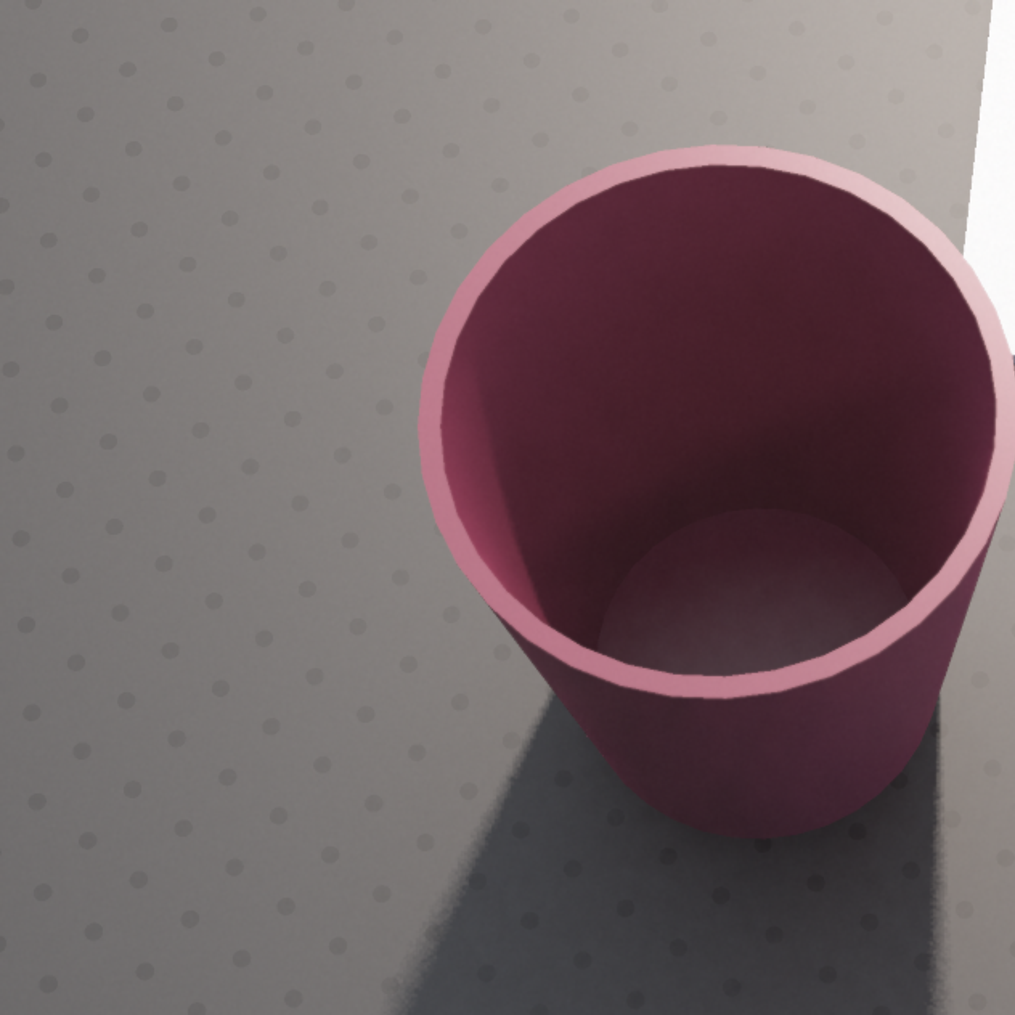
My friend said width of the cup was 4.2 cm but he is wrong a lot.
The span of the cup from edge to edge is 7.9 cm.
